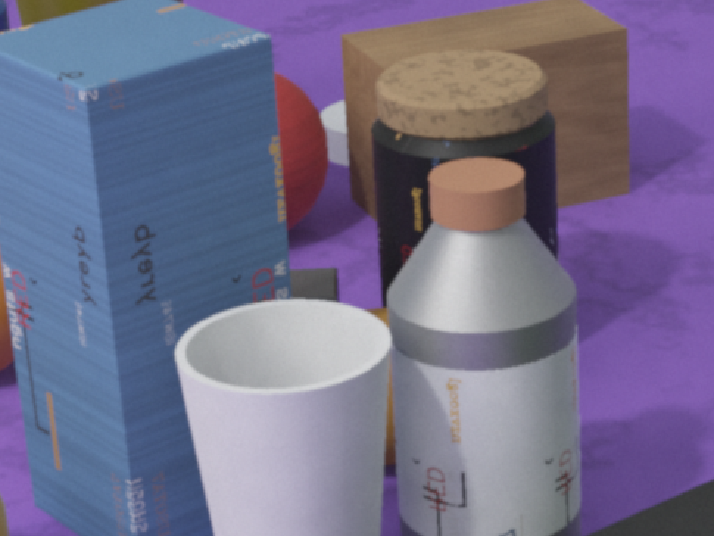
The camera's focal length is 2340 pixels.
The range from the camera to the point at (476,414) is 29.3 in.
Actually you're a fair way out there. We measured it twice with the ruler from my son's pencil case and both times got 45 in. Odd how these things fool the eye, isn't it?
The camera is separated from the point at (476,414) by 45 in.
